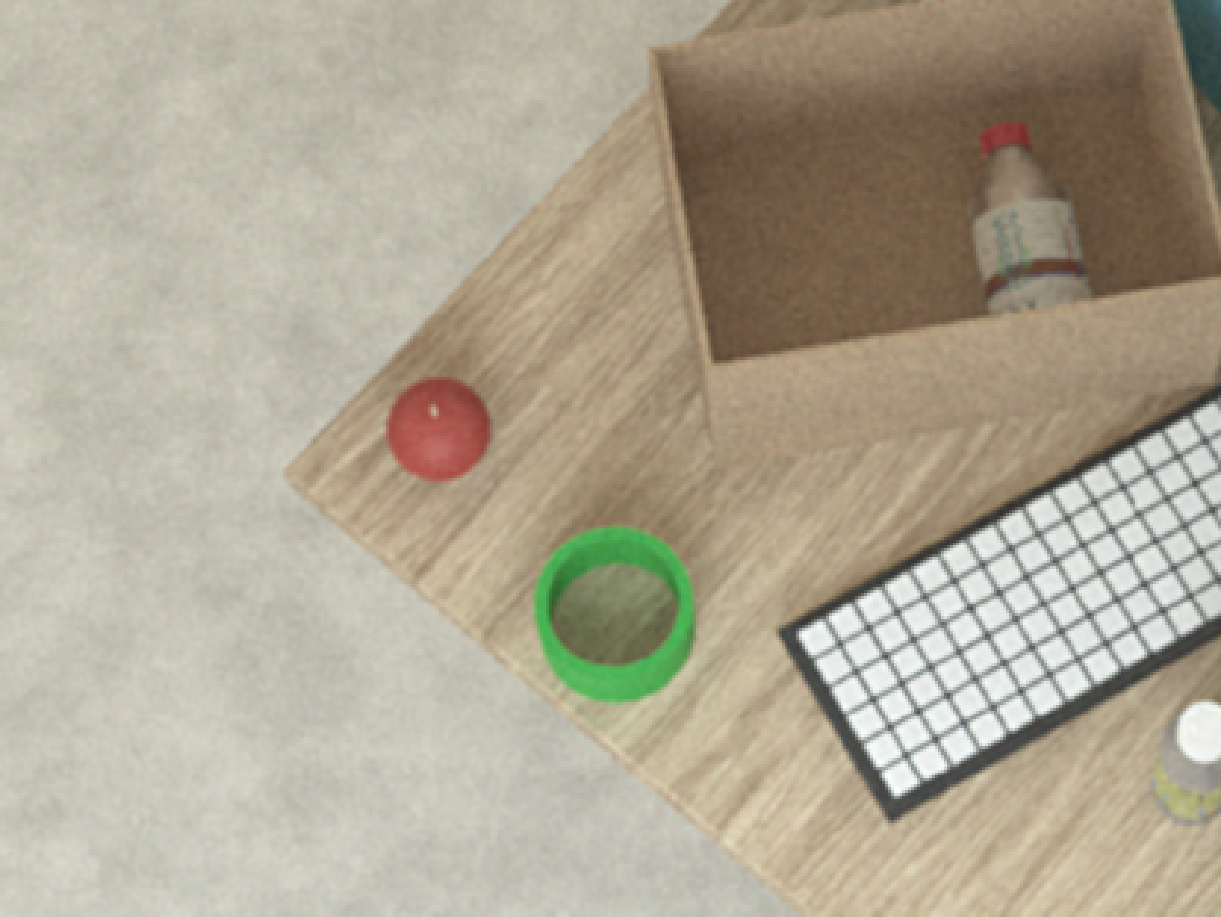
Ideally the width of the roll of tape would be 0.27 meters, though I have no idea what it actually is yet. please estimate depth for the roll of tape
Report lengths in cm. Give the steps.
Real span ≈ 9.1 cm
Opposite edges: (535, 616), (694, 616)
Apparent span = 694 − 535 = 159 px
Focal length ≈ 4600 px
Distance from the camera = focal length × real span / apparent span = 4600 × 9.1 / 159 = 263.3 cm
